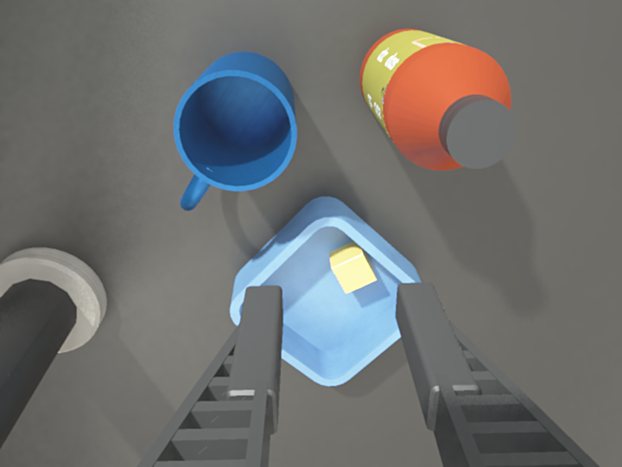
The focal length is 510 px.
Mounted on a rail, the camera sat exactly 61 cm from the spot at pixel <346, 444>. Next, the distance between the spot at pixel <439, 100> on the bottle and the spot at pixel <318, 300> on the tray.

Straight line: 28.1 cm.

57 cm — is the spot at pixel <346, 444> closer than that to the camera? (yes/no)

no

